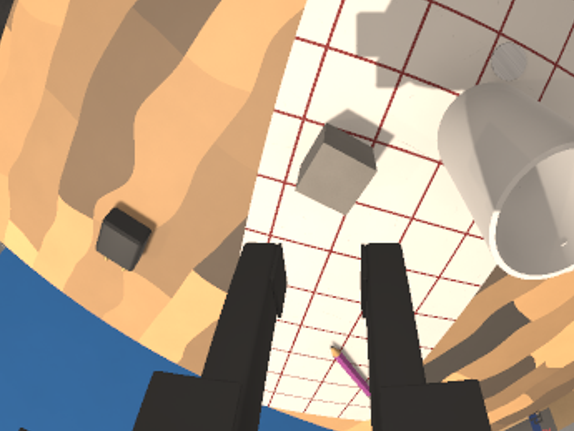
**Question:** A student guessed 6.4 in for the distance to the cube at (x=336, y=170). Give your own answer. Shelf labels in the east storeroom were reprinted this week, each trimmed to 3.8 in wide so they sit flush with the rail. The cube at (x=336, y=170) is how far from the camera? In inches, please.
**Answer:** 7.9 in

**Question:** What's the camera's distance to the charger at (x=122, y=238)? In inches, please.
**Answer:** 10.6 in

